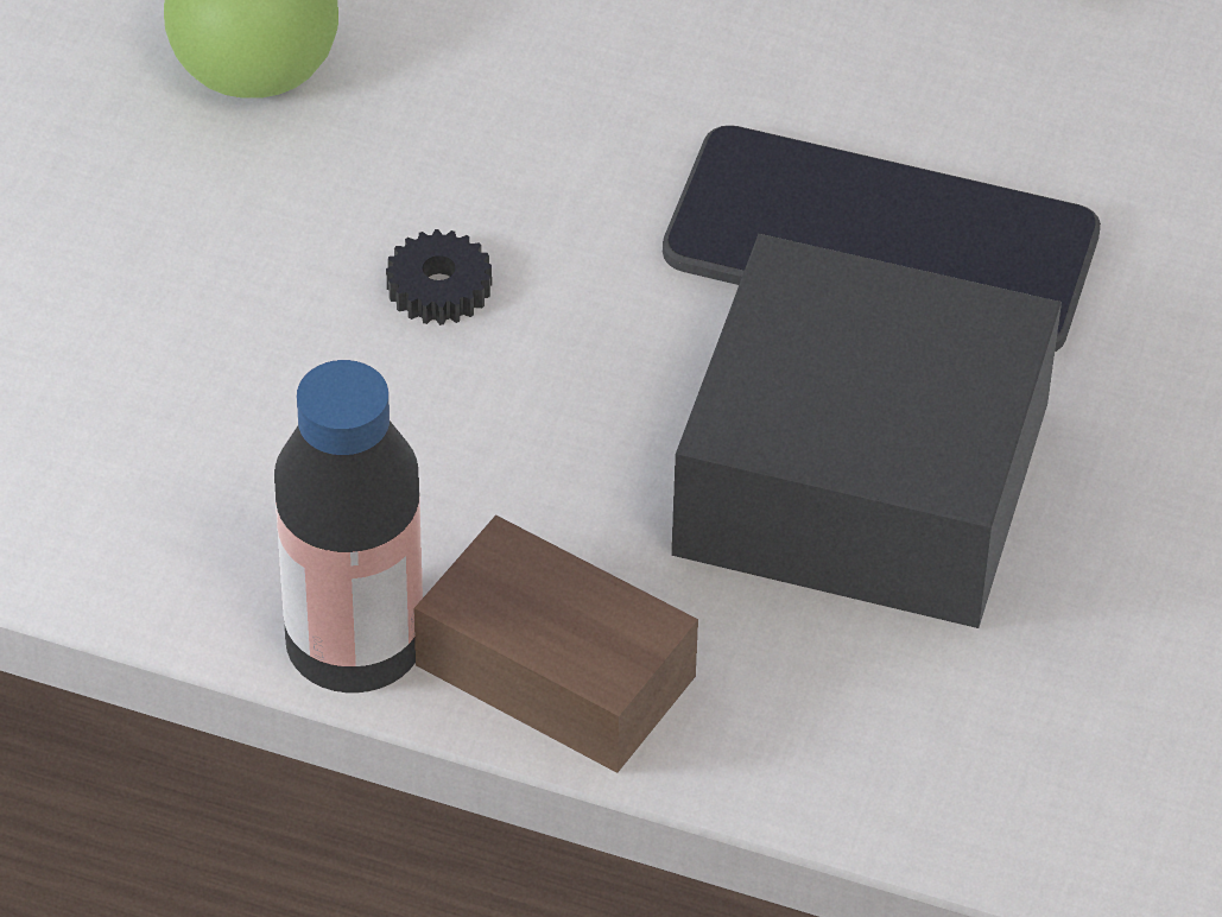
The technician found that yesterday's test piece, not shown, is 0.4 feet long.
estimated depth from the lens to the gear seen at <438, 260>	5.4 feet
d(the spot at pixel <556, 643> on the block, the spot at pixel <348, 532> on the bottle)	0.3 feet
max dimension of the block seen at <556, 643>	0.3 feet
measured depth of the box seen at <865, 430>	5 feet
